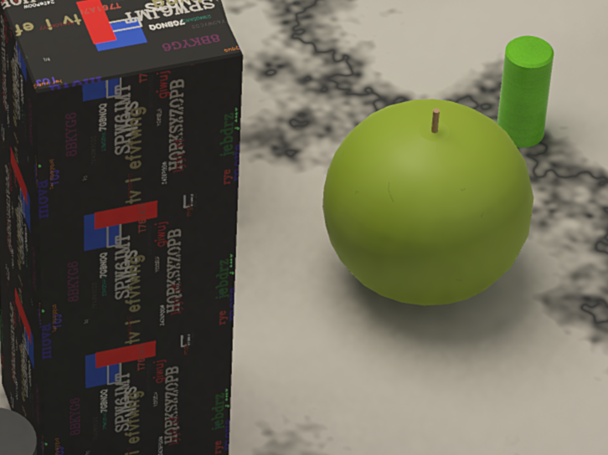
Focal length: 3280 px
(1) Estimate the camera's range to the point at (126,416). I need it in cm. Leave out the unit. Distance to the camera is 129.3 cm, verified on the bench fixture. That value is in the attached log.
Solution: 129.3
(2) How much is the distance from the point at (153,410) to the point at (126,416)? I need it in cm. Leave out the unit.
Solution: 1.1
